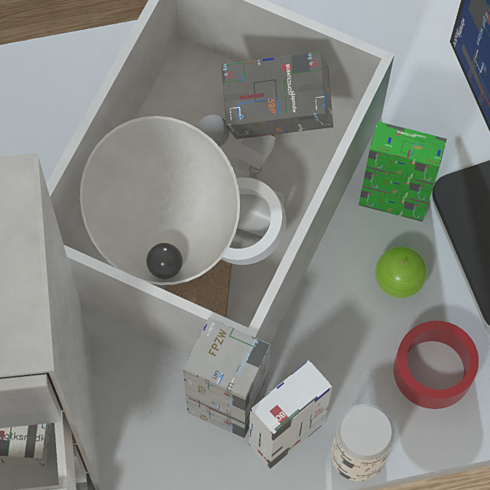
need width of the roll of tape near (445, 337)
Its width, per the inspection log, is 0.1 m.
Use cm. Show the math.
Actual size: about 10.0 cm, as given
No estimate is needed, so the answer is 10.0 cm.
